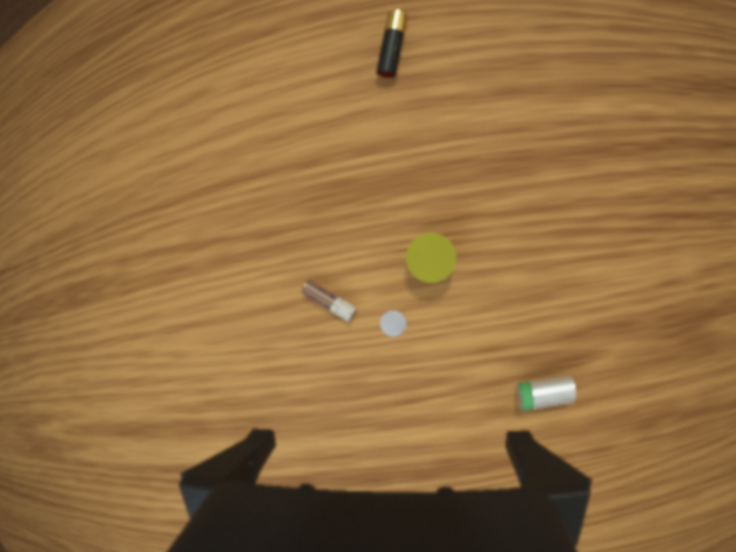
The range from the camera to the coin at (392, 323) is 360 mm.
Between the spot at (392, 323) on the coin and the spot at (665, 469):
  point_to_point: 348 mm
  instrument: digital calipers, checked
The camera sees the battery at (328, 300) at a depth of 355 mm.
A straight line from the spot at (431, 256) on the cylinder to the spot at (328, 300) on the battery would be 98 mm long.
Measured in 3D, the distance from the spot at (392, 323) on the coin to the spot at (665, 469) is 348 mm.
